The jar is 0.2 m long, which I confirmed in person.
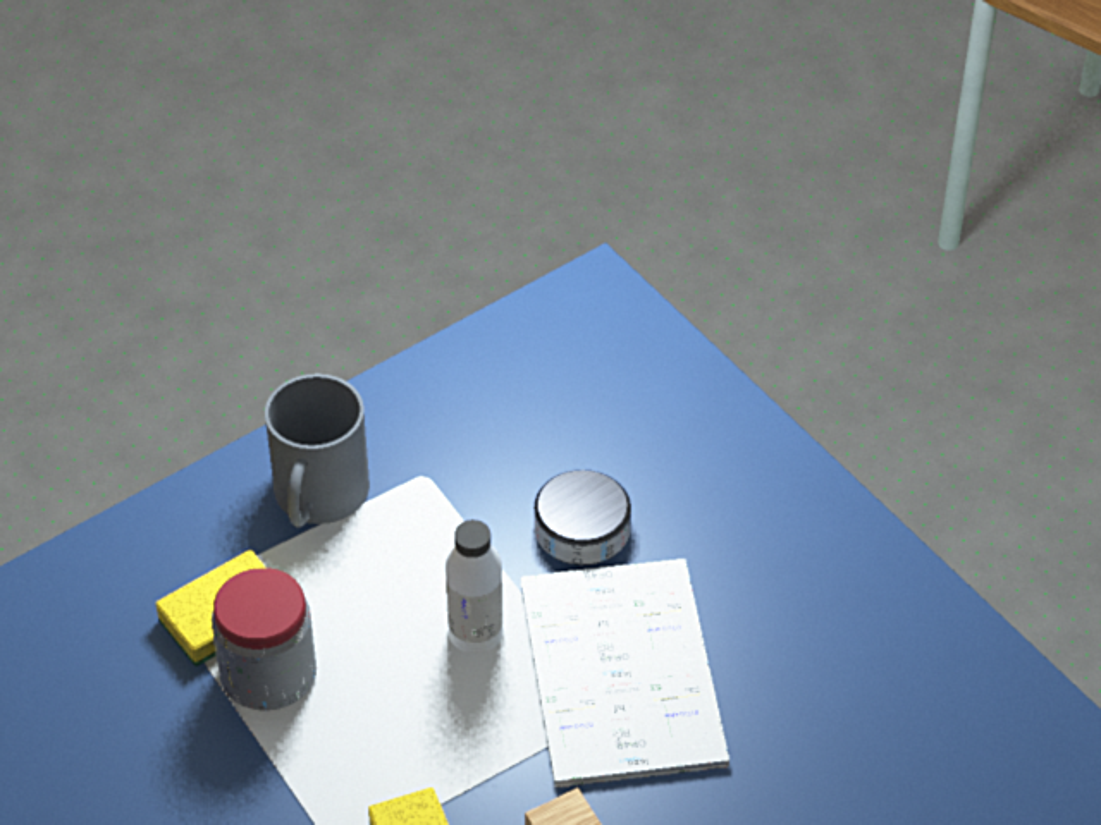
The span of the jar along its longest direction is 0.2 m.
